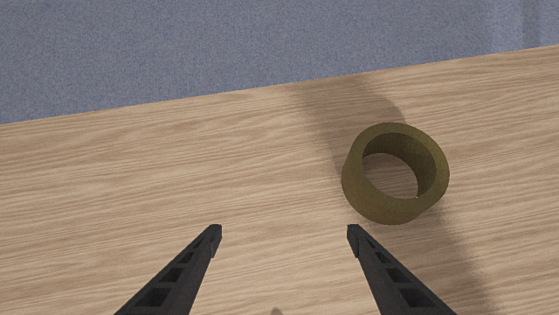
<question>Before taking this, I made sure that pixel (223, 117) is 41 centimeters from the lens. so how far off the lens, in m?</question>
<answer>0.41 m.</answer>
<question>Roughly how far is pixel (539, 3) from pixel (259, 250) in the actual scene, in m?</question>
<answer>2.338 m.</answer>
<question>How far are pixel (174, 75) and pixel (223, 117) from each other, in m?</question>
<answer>1.291 m.</answer>
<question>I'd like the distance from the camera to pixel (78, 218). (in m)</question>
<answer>0.349 m.</answer>
